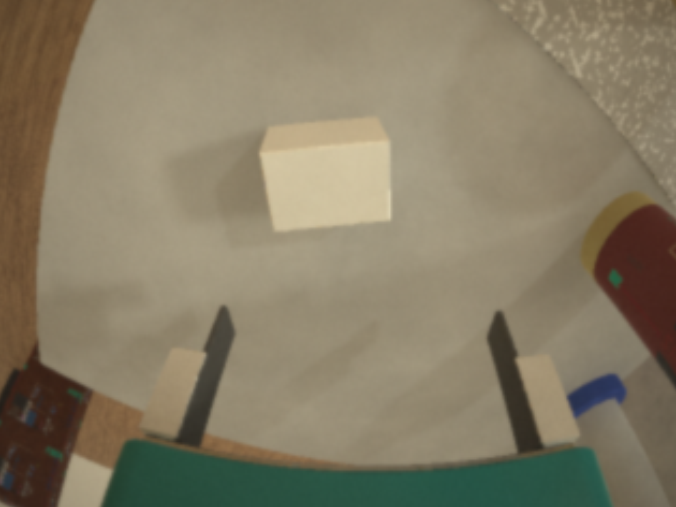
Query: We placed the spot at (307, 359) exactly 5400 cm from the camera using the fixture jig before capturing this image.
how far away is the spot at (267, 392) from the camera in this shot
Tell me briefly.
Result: 24.2 cm.
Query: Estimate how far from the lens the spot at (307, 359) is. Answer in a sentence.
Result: Roughly 22.1 cm. The 5400 cm figure must have the wrong number or unit.
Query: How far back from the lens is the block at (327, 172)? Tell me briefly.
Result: 11.8 cm or so.
